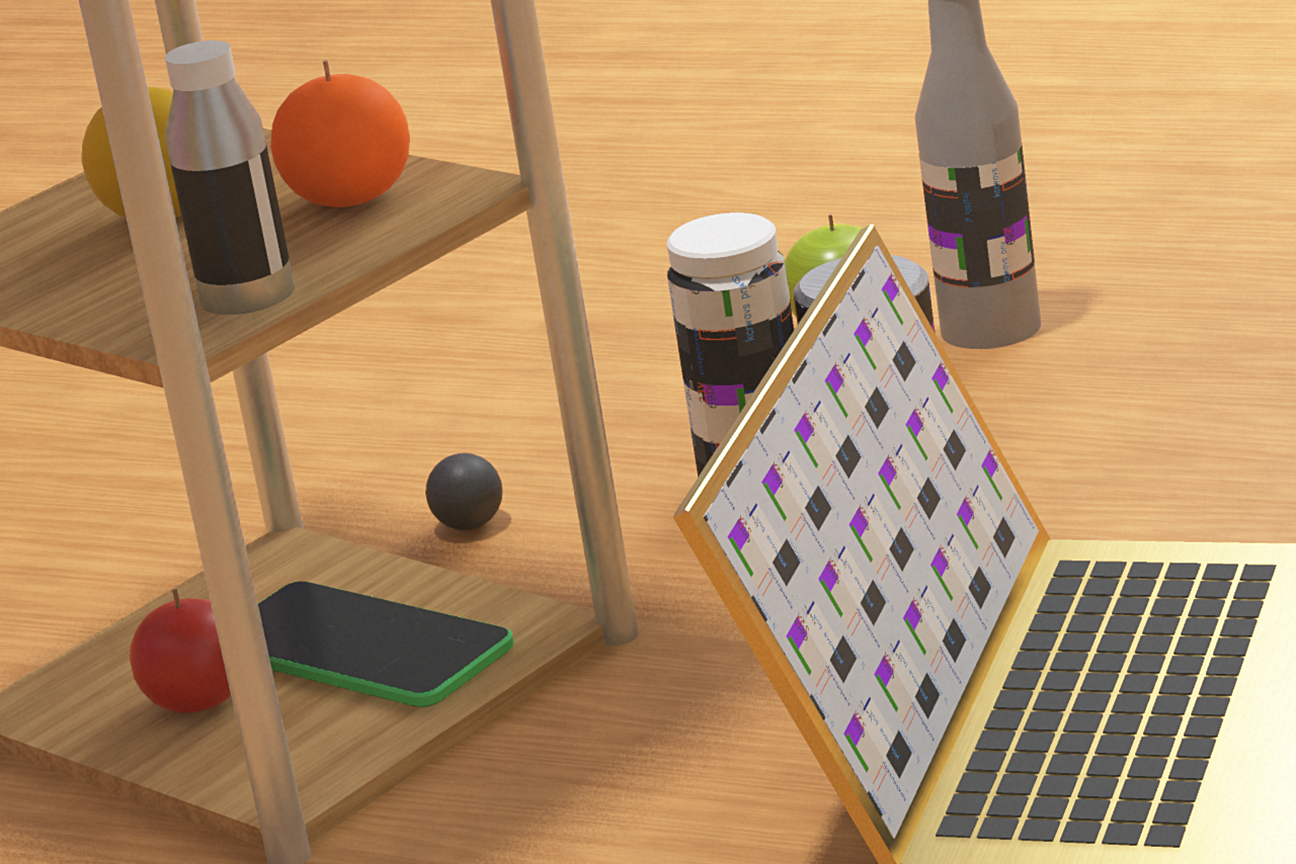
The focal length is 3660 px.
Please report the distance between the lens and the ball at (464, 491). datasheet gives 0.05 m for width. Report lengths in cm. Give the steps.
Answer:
Physical span = 5.0 cm (as stated)
Edge pixels: (425, 491), (502, 491)
Apparent span = 502 − 425 = 77 px
Depth = focal length × physical span / apparent span = 3660 × 5.0 / 77 = 237.7 cm
